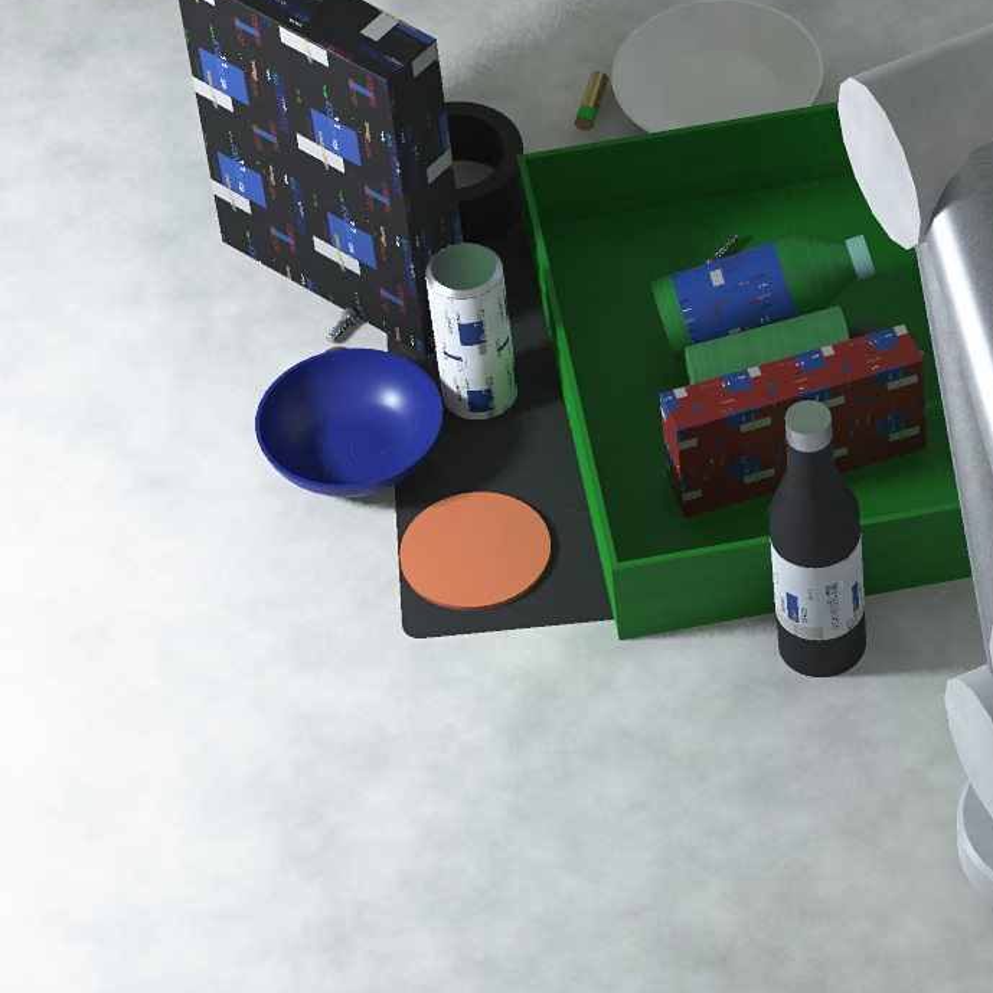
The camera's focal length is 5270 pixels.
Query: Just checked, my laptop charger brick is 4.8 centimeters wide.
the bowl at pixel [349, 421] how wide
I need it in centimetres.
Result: 13 centimeters
